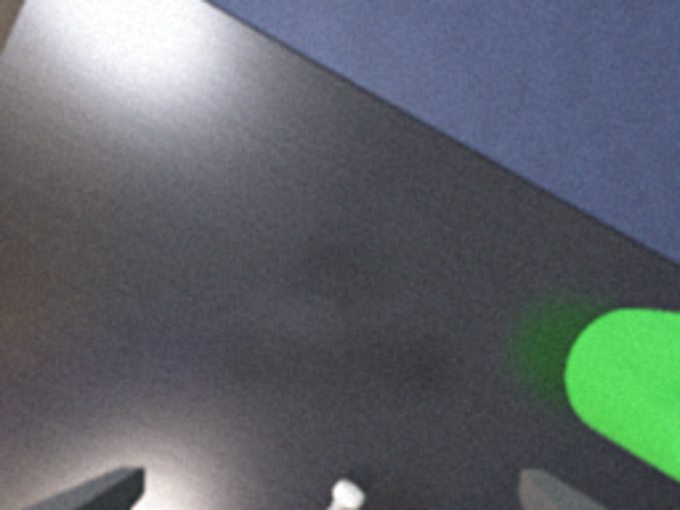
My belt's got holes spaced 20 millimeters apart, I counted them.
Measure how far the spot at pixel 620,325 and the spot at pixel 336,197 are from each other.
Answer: About 119 millimeters apart.
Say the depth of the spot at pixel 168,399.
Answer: Roughly 202 millimeters from the viewpoint.
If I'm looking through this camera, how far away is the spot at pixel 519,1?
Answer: Maybe 849 millimeters.
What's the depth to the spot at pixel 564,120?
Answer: The depth is 839 millimeters.
